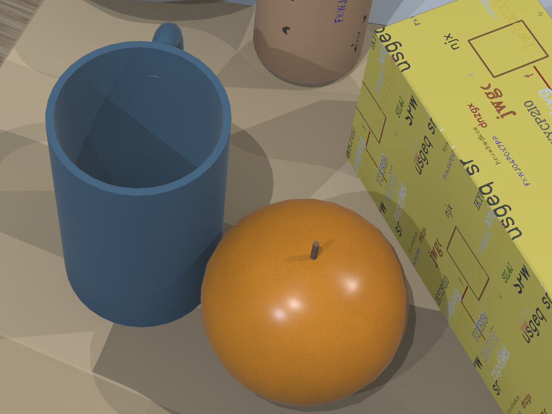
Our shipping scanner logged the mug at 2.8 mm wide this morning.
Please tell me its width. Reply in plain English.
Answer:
Roughly 66 mm. The 2.8 mm figure must have the wrong number or unit.
